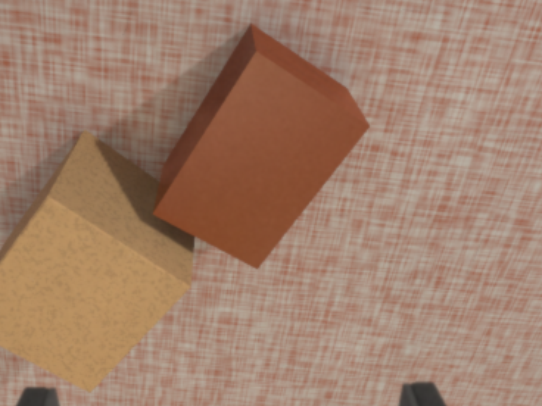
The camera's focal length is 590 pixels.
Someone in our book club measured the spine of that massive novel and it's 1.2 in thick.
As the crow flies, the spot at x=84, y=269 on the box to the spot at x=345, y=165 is 5.4 in.
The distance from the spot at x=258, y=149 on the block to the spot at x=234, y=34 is 2.4 in.
